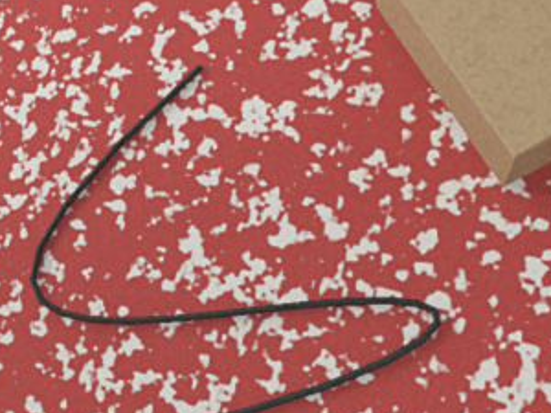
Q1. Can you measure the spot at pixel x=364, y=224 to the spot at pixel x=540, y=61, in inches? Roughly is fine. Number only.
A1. 4

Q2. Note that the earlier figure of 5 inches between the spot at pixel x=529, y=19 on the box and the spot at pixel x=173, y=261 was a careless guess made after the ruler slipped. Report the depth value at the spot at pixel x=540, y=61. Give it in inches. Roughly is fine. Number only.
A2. 12

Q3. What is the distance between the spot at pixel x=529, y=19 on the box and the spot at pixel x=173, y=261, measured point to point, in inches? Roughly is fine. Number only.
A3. 7

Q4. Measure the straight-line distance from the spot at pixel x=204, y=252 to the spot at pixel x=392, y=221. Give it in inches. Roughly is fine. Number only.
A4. 3

